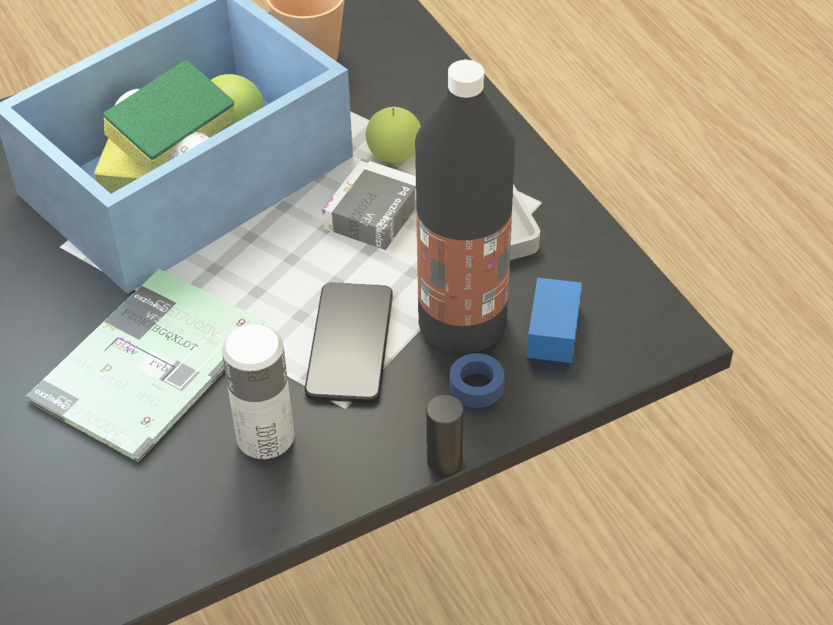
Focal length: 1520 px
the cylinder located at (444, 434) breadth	3 centimeters.
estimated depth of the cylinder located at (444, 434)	134 centimeters.
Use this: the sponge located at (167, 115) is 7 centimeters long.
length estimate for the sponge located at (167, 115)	7 centimeters.
